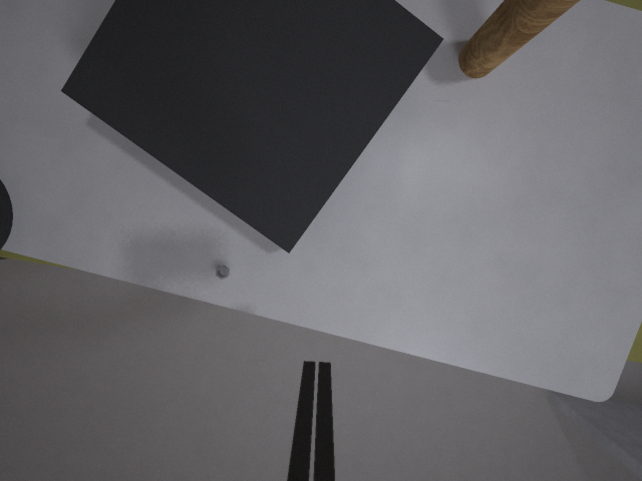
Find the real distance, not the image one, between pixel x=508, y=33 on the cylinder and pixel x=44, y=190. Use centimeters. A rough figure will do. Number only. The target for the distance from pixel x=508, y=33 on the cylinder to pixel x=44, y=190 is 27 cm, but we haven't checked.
34

